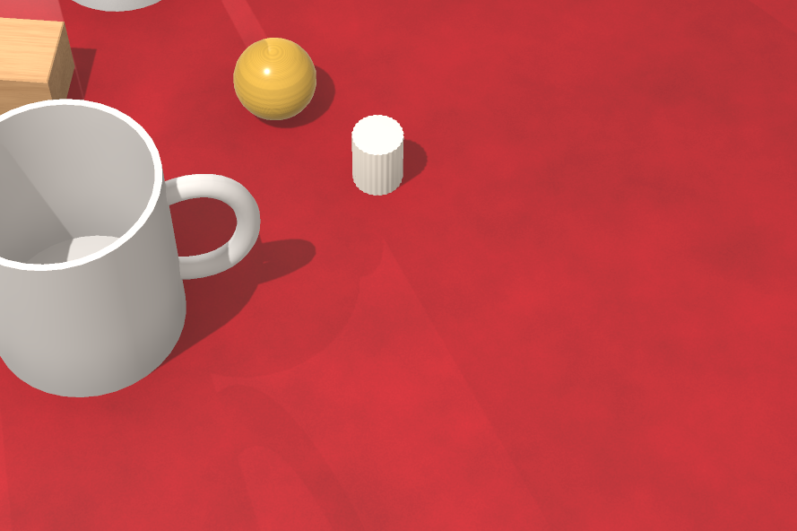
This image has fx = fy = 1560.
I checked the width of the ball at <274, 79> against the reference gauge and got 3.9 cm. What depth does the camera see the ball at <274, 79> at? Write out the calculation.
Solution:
Real size ≈ 3.9 cm, as given
Edge pixels: (233, 78), (316, 78)
Size in the image = 316 − 233 = 83 px
Depth = focal length × real size ÷ size in the image = 1560 × 3.9 ÷ 83 = 73.3 cm
